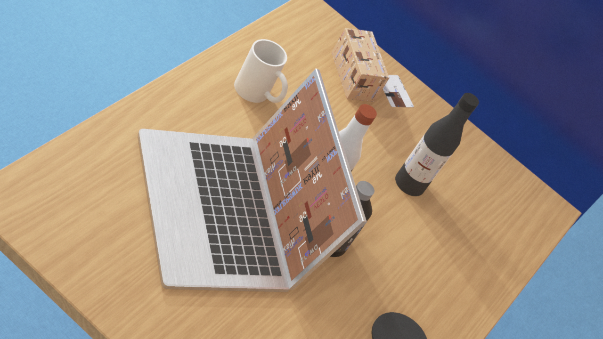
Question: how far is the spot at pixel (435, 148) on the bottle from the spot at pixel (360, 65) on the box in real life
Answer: 0.26 m

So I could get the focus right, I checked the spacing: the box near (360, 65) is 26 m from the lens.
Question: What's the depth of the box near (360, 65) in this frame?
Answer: That 26 m doesn't fit this picture. I'd estimate 1.96 m.

